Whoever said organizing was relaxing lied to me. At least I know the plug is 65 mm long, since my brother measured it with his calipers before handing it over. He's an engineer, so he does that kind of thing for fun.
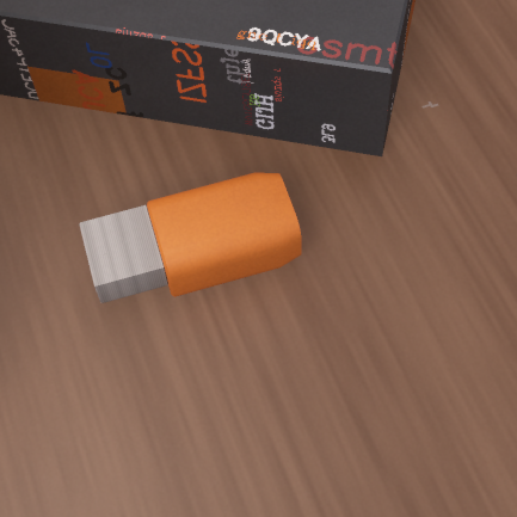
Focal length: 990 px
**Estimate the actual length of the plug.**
65 mm

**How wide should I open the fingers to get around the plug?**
31 mm

